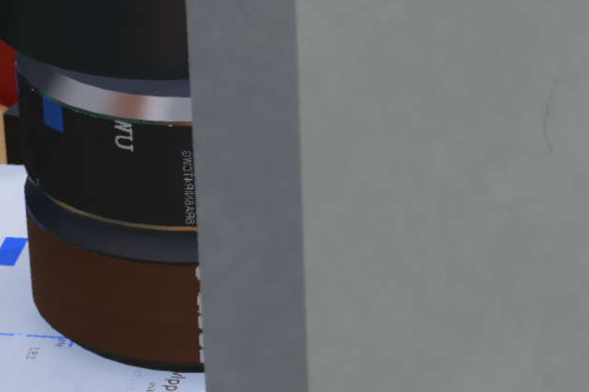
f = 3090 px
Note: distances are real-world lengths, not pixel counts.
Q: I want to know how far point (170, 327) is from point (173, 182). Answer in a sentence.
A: The 3D distance between point (170, 327) and point (173, 182) comes to 3.7 centimeters.
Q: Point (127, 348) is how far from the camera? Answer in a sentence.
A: The distance from the camera to point (127, 348) is 70.9 centimeters.
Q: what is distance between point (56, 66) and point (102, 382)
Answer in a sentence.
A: In the real scene, point (56, 66) and point (102, 382) are separated by 7.4 centimeters, point to point.
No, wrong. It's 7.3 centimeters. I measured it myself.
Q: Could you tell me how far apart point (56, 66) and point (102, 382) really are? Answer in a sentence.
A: The Euclidean distance from point (56, 66) to point (102, 382) measures 7.3 centimeters.
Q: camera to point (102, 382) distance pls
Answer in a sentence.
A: Point (102, 382) is at a depth of 70 centimeters.
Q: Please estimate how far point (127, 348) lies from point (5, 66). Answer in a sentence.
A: The segment joining point (127, 348) and point (5, 66) has a length of 25 centimeters.
